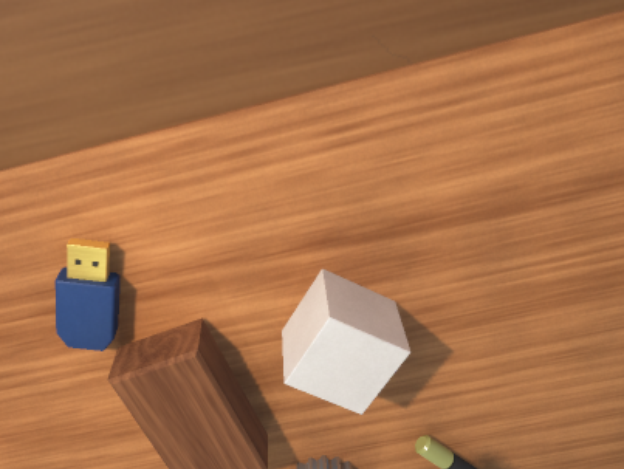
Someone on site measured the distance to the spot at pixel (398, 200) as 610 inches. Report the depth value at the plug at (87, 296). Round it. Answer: 8 inches
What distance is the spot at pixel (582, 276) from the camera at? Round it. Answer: 8 inches
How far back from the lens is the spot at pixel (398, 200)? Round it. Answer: That 610 inches doesn't fit this picture. I'd estimate 8 inches.
